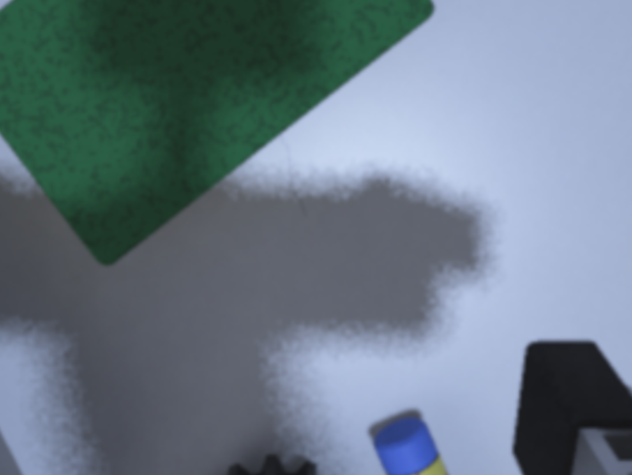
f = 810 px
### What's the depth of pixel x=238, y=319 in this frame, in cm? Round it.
24 cm.

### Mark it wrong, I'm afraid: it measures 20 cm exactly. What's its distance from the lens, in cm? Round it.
20 cm.

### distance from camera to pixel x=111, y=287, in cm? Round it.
20 cm.

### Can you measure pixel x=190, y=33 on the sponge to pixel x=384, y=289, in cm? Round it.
8 cm.

